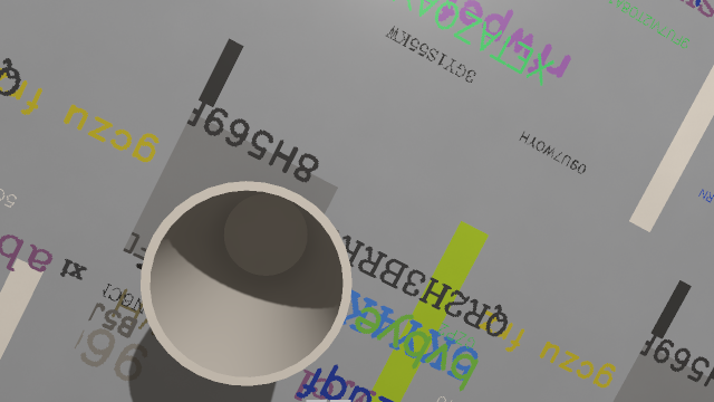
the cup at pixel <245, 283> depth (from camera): 10.8 inches.
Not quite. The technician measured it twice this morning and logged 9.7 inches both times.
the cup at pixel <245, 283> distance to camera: 9.7 inches.
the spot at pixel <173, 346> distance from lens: 6.6 inches.
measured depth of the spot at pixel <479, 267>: 10.8 inches.
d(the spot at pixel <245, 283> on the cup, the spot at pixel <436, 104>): 4.6 inches.
